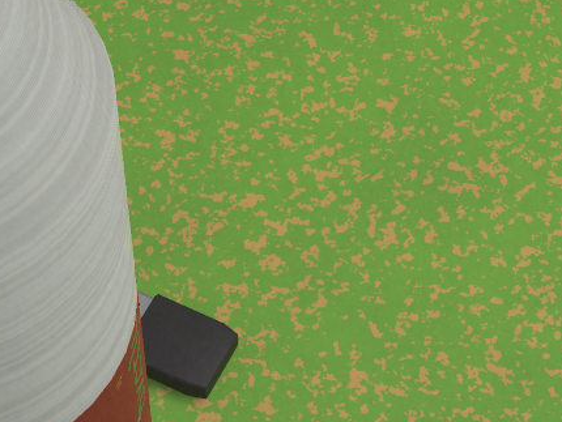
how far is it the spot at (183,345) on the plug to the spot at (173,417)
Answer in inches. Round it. 1
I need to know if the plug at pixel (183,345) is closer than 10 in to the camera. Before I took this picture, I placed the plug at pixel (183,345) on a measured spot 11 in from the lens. no
